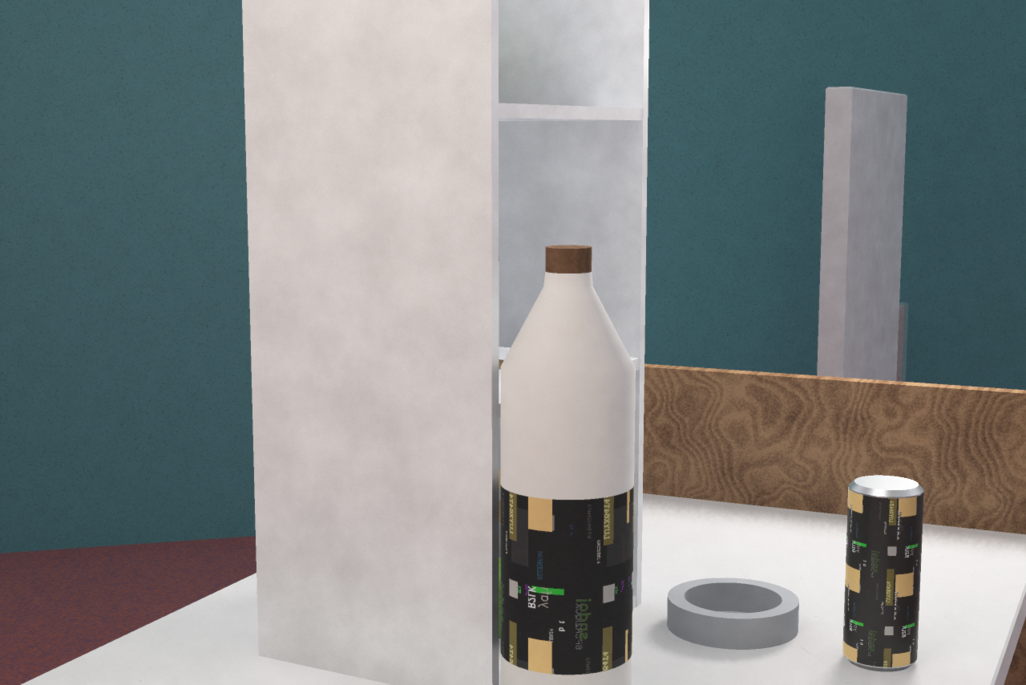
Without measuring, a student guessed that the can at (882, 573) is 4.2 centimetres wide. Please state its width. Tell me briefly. The can at (882, 573) has a width of 5.2 centimetres.
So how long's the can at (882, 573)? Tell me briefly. The true length of the can at (882, 573), not its pixel size, is 13.9 centimetres.
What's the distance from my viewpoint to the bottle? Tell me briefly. The camera sees the bottle at a depth of 91.5 centimetres.
